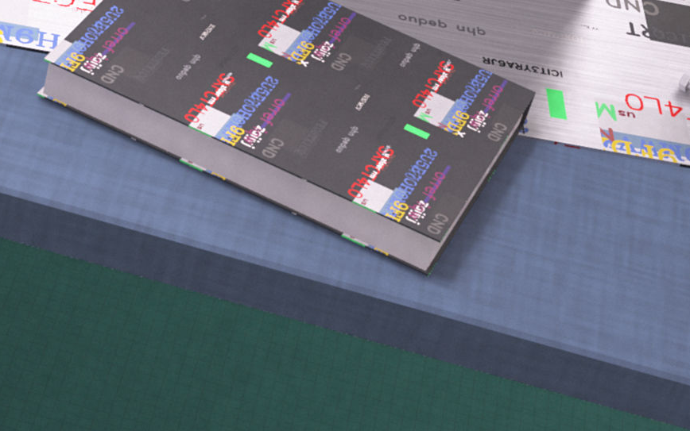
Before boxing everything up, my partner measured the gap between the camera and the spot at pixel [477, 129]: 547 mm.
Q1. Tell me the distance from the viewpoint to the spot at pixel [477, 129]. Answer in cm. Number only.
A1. 54.7

